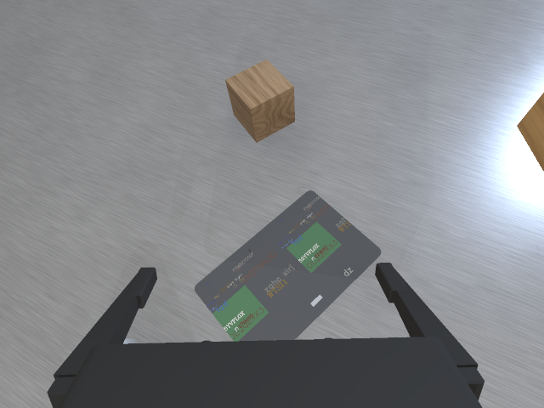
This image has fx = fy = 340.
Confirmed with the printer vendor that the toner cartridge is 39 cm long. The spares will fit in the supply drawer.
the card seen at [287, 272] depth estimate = 17.8 cm
